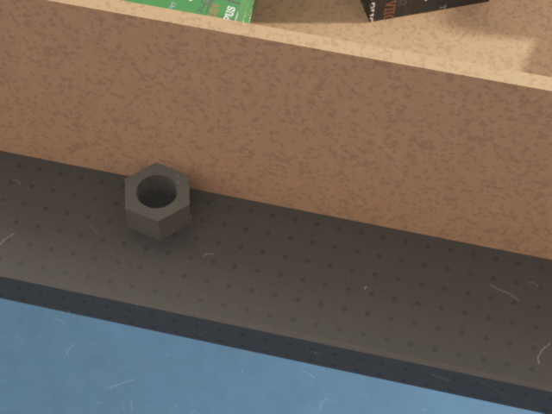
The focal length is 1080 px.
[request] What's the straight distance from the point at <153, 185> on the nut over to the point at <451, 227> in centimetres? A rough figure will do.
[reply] about 15 cm
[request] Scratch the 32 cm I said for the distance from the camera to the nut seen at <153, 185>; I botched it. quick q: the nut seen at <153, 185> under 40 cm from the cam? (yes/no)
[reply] no
